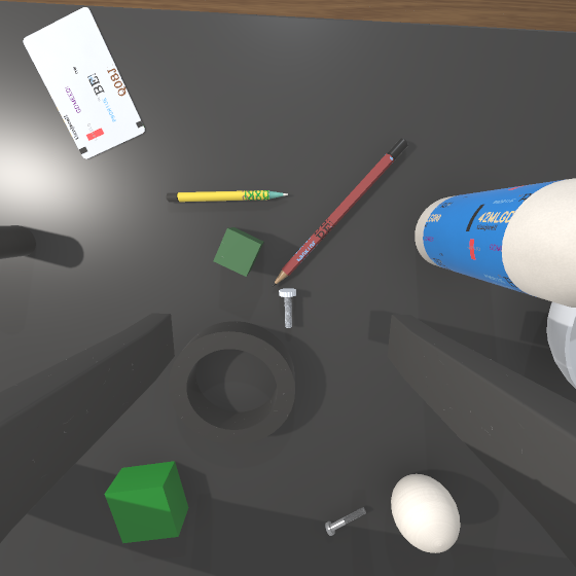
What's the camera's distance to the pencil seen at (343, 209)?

approx. 22.3 cm

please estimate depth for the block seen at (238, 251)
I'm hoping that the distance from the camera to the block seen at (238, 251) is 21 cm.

approx. 21.2 cm

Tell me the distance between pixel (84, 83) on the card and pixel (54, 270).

approx. 14.6 cm

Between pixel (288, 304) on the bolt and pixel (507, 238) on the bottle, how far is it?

approx. 15.1 cm

